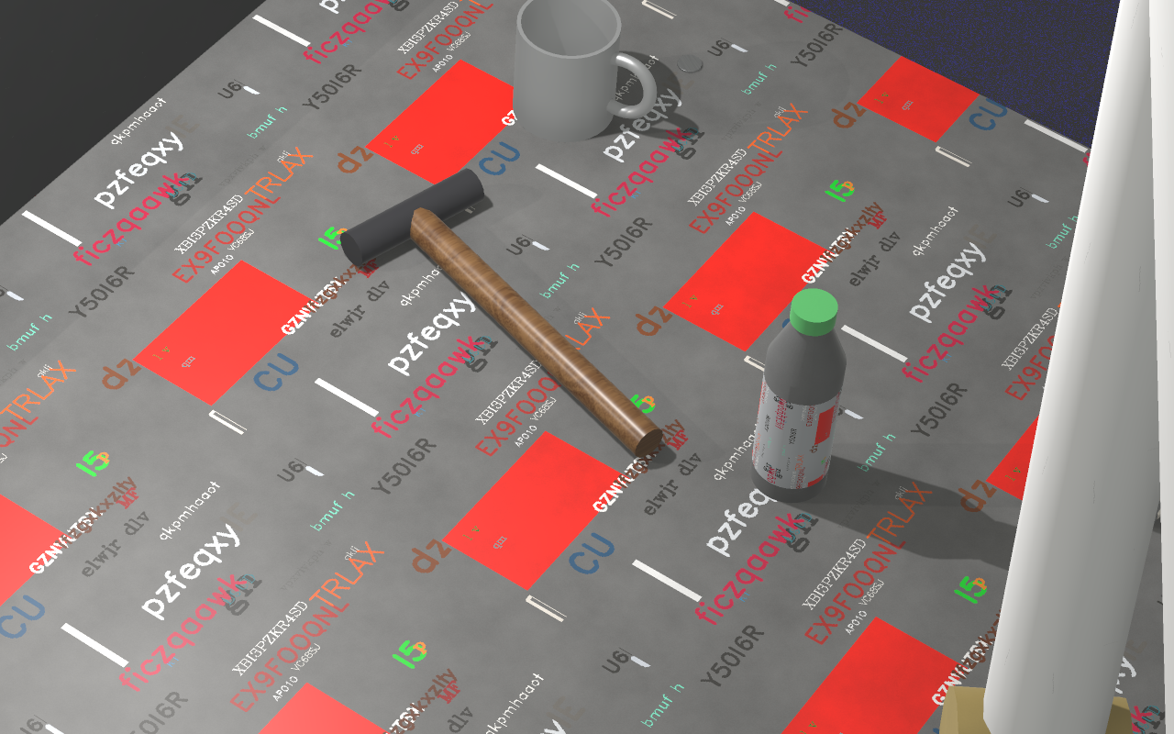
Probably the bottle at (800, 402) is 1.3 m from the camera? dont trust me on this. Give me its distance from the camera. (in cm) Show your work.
Real size ≈ 5.2 cm
Opposite edges: (762, 389), (839, 401)
Size in pixels = √((839 - 762)² + (401 - 389)²) = 78 px
Focal length ≈ 3240 px
Distance from the camera = focal length · real size / size in pixels = 3240 · 5.2 / 78 = 216.0 cm
